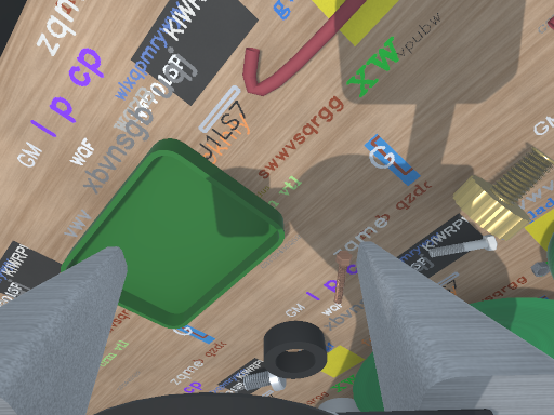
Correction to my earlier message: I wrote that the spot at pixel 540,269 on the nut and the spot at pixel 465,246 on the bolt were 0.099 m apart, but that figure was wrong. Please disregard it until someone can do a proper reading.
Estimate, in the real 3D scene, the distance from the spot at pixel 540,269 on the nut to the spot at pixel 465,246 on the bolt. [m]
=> Approx. 0.072 m
